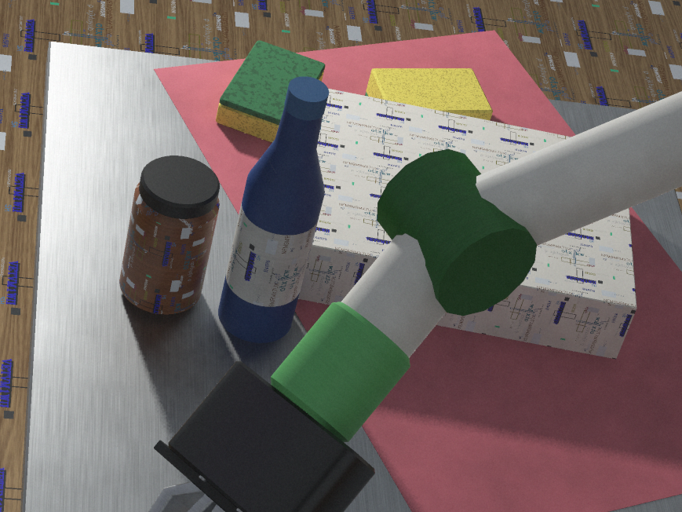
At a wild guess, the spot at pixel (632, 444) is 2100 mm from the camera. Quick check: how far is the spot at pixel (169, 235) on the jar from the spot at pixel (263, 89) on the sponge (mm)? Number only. 297
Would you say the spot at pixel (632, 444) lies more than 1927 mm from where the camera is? No
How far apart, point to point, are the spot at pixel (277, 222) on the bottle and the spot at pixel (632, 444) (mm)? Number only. 338
